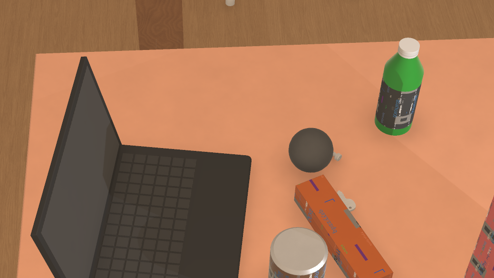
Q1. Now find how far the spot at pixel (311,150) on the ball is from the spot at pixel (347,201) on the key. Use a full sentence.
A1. The distance from the spot at pixel (347,201) on the key to the spot at pixel (311,150) on the ball is 0.09 m.

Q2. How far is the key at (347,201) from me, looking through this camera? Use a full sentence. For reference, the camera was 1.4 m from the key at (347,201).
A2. The distance between the lens and the key at (347,201) is 1.4 m.

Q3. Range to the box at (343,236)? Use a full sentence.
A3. The distance between the lens and the box at (343,236) is 1.32 m.

